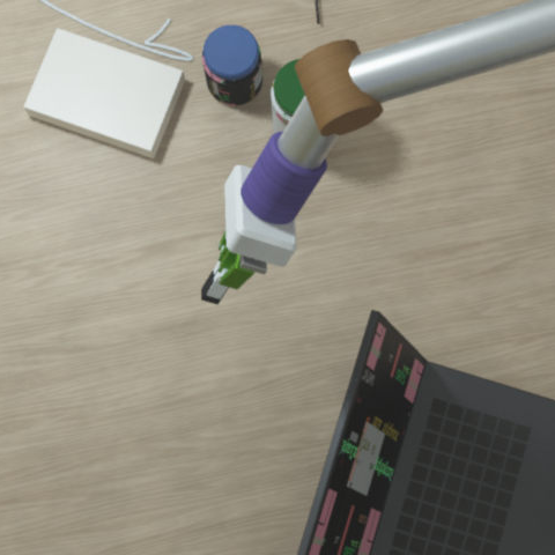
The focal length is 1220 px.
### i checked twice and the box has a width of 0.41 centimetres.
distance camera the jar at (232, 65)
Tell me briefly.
135 centimetres, roughly.

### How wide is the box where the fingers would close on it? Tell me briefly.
It looks closer to 11 centimetres, so I'd double-check that 0.41 centimetres.

